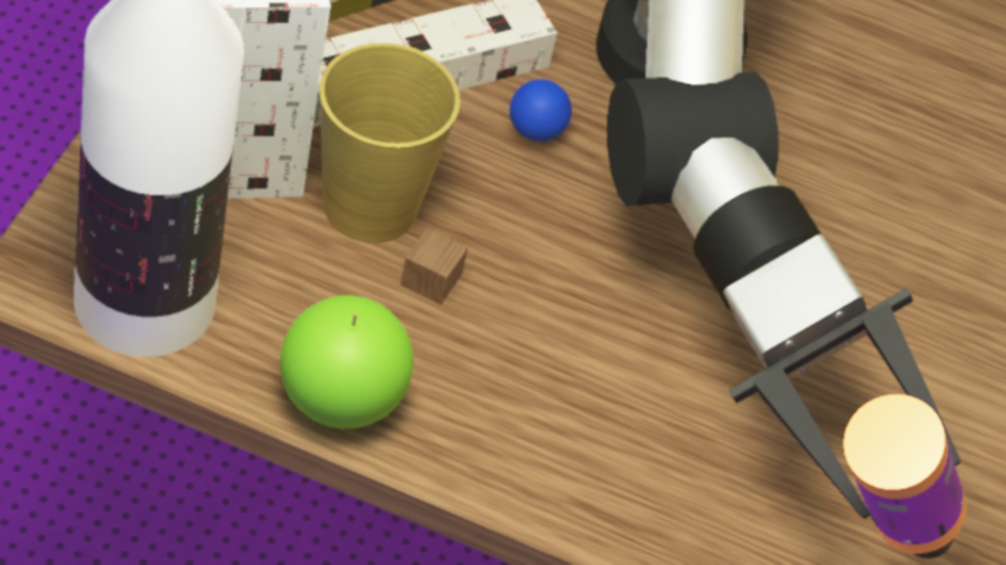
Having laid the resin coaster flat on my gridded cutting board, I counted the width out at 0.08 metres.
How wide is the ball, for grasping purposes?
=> ~0.04 metres
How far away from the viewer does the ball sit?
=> ~1.7 metres
